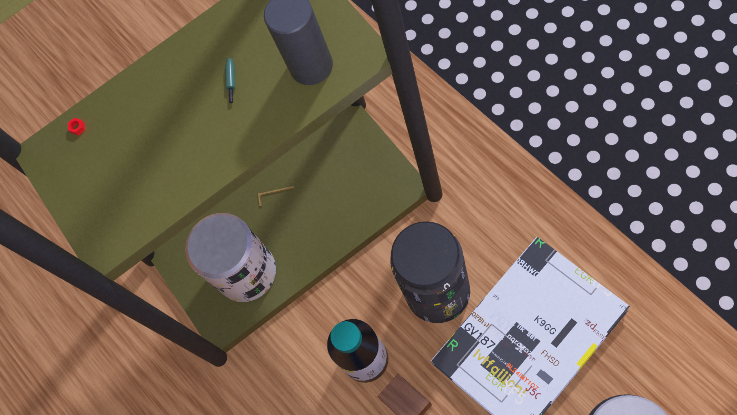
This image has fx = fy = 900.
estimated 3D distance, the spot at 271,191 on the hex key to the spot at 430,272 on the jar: 283 millimetres
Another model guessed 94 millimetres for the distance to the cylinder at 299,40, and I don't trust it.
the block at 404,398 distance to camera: 977 millimetres
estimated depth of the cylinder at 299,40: 708 millimetres
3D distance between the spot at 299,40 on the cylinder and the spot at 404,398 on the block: 443 millimetres
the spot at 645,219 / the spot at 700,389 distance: 739 millimetres
